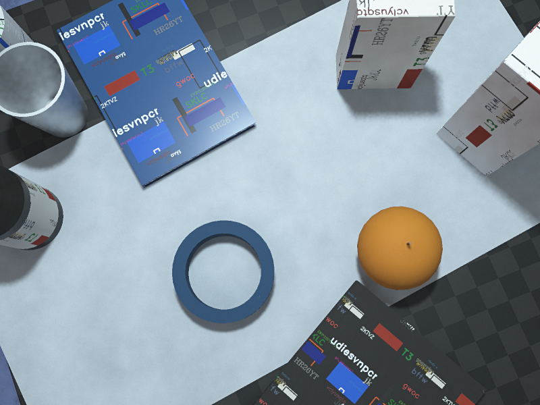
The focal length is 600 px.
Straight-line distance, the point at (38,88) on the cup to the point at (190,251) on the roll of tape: 9.2 inches.
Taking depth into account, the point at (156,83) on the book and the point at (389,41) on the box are 10 inches apart.
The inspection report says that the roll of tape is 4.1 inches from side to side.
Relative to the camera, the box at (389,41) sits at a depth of 21.7 inches.
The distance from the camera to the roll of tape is 24.4 inches.
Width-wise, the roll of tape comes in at 4.1 inches.
